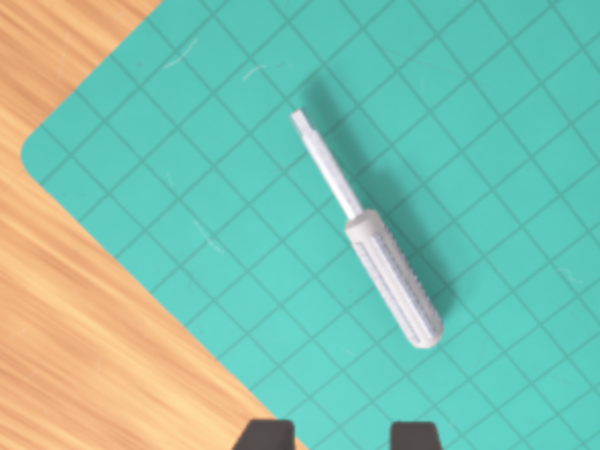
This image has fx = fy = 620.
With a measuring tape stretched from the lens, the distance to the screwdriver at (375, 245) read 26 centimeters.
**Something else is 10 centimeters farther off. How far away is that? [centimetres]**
36 centimeters

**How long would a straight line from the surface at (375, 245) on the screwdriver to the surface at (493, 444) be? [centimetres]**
11.9 centimeters

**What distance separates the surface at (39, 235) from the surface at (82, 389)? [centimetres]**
7.5 centimeters

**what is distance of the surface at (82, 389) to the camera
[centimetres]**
31.1 centimeters

